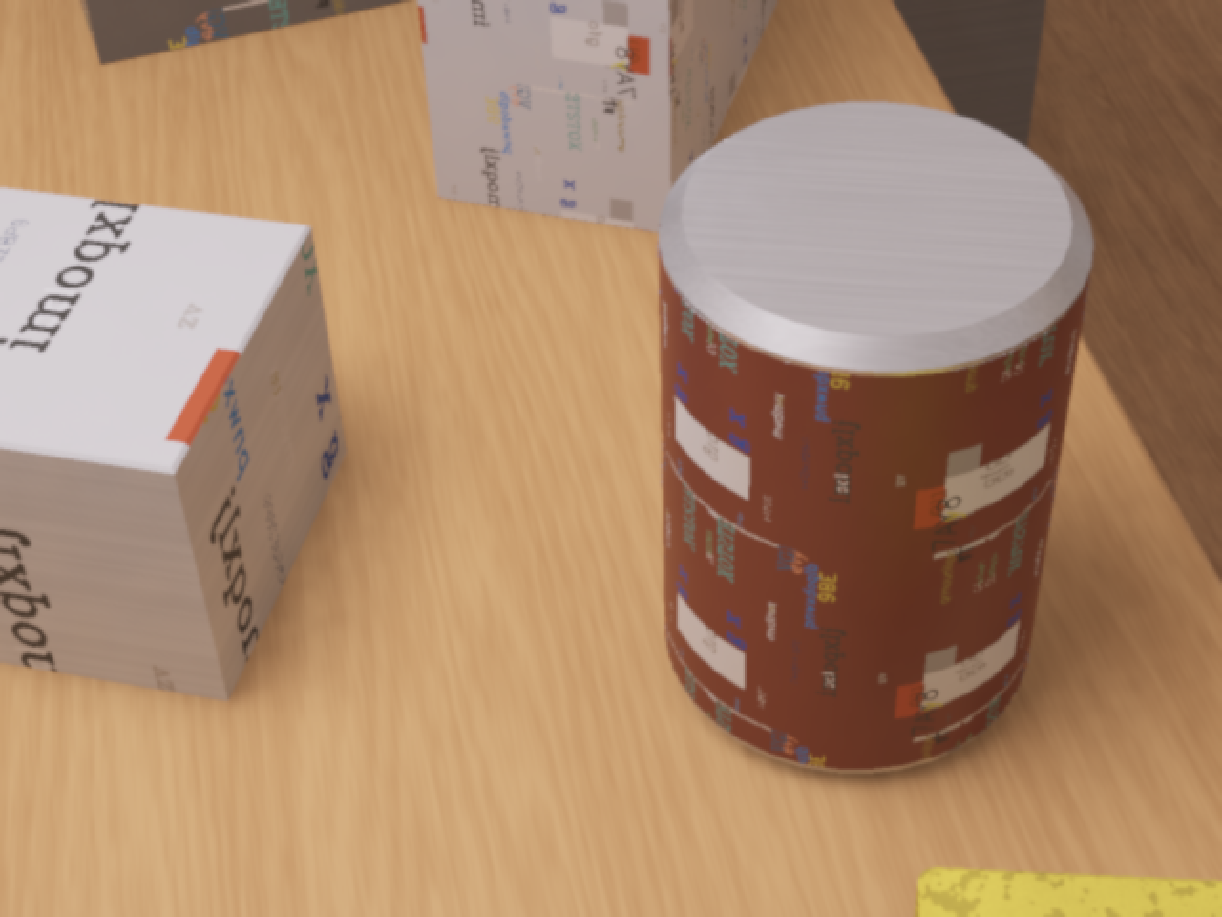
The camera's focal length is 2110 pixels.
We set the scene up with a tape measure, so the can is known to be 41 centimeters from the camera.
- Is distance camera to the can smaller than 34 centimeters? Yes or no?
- No.
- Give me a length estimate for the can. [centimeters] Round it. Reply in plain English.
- 15 centimeters.
